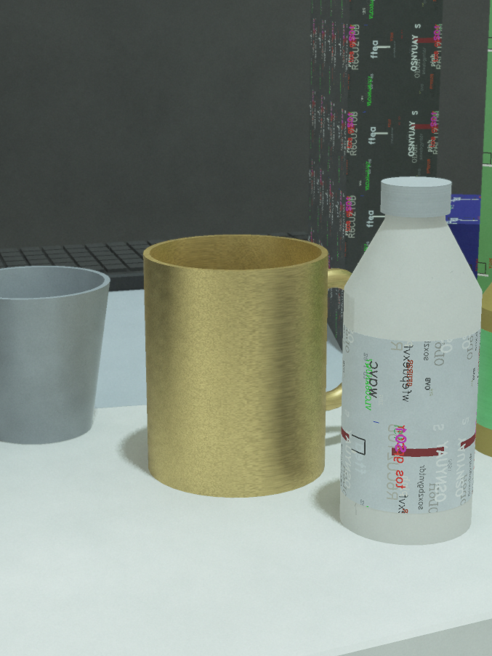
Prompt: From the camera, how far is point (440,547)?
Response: It's about 559 mm away.

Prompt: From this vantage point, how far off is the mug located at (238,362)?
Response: It's roughly 597 mm from the lens.

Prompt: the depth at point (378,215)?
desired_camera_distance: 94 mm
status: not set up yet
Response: I'd say 833 mm.

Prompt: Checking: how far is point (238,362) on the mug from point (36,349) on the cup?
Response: Around 125 mm, point to point.

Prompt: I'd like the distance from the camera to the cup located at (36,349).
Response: About 665 mm.

